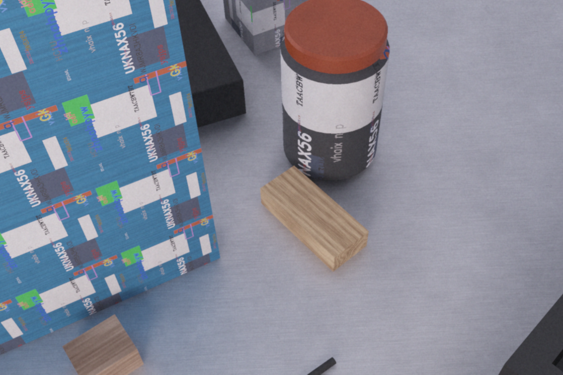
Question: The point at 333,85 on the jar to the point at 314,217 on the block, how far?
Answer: 10.3 centimeters

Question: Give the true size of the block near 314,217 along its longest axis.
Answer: 8.7 centimeters

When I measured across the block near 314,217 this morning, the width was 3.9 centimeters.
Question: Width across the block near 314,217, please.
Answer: 3.9 centimeters

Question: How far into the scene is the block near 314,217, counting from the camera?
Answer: 48.6 centimeters

